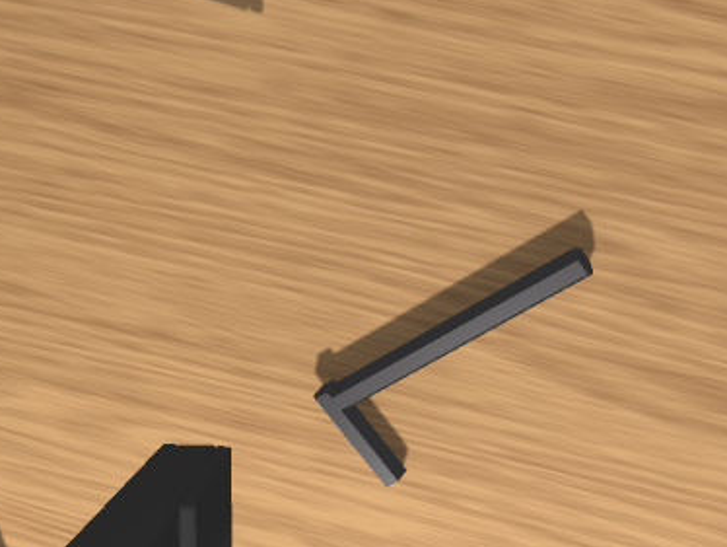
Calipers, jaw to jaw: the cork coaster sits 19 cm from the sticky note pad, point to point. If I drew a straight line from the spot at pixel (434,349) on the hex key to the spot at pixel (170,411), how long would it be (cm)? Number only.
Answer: 6.6
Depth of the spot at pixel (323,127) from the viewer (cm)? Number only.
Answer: 19.3
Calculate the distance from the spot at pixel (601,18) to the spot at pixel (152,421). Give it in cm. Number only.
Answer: 13.2
